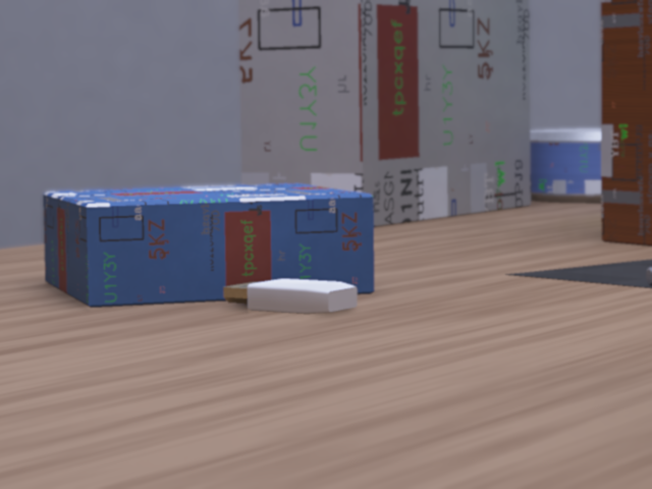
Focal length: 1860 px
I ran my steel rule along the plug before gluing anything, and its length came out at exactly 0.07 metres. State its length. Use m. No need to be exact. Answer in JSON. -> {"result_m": 0.07}
